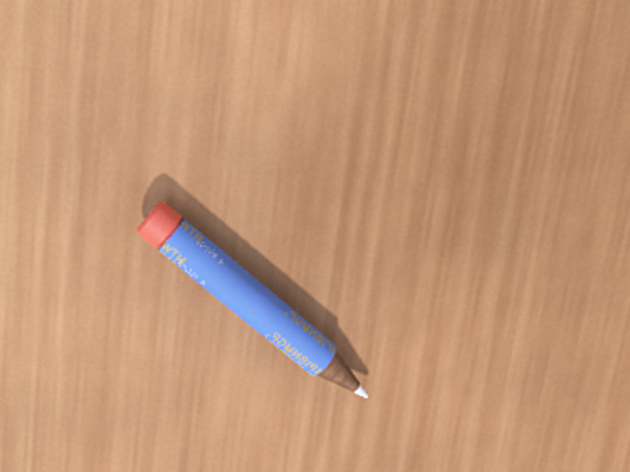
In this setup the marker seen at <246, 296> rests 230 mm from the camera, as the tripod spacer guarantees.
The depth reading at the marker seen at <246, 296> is 230 mm.
